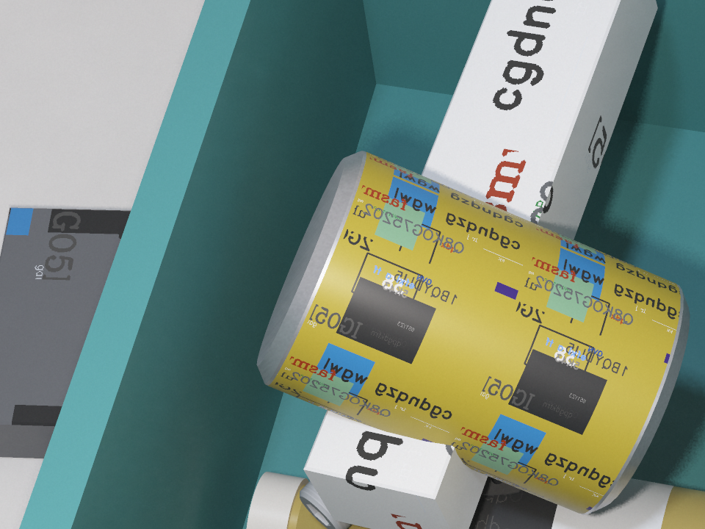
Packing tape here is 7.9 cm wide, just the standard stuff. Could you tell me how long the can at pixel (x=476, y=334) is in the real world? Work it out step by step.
Depth: about 71.7 cm
Endpoints: (294, 259), (663, 414)
Span in the image = sqrt((663 - 294)^2 + (414 - 259)^2) = 400 px
Focal length: about 2480 px
Physical span = depth * span in the image / focal length = 71.7 * 400 / 2480 = 11.6 cm
